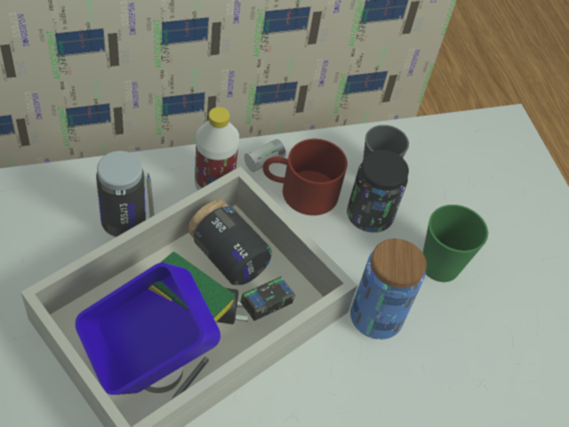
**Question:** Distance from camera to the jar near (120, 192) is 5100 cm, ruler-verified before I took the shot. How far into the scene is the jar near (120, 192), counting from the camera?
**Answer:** That 5100 cm doesn't fit this picture. I'd estimate 118.8 cm.

